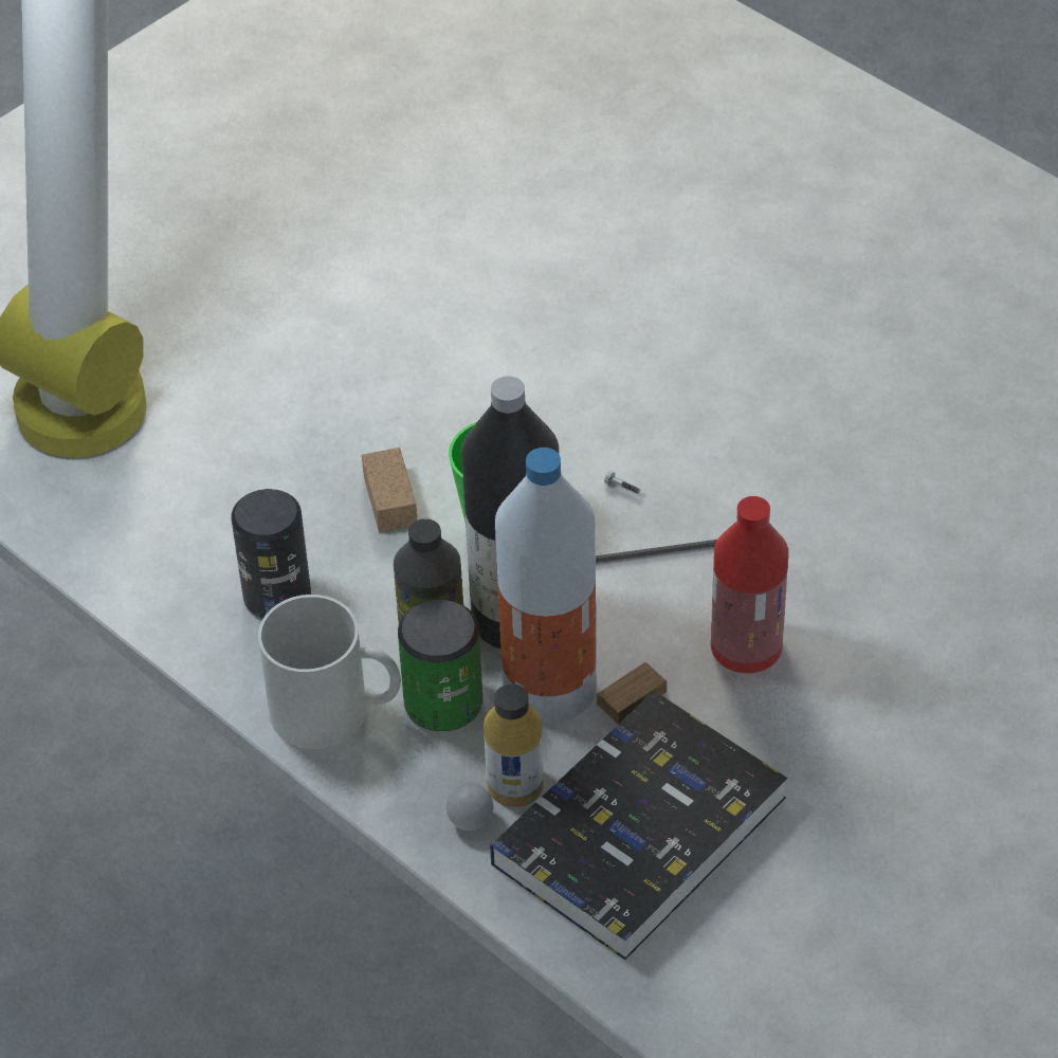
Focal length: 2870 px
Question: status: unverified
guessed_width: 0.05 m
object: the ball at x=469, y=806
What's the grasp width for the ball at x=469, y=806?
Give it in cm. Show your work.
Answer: Distance ≈ 256.3 cm
Edge pixels: (445, 806), (493, 806)
Apparent size = 493 - 445 = 48 px
Actual size = distance × apparent size / focal length = 256.3 × 48 / 2870 = 4.3 cm
